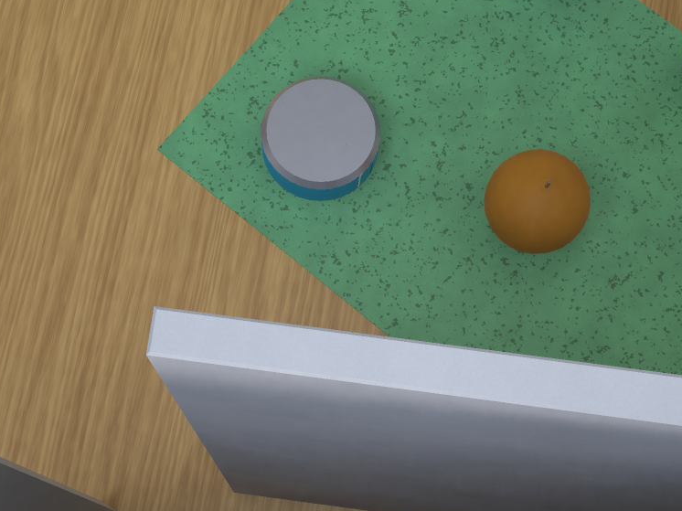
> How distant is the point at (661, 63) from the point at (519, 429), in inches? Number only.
24
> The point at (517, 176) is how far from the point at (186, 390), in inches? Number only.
19
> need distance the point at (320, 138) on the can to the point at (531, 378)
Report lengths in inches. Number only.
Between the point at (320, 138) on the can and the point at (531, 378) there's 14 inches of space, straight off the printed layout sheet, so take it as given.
14
